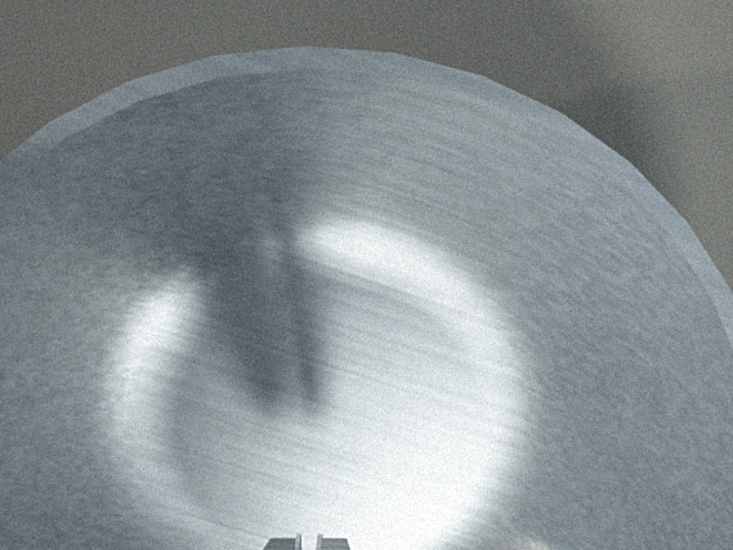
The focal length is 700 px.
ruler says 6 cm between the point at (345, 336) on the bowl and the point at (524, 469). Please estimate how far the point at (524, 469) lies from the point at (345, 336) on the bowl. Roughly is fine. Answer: 6 cm
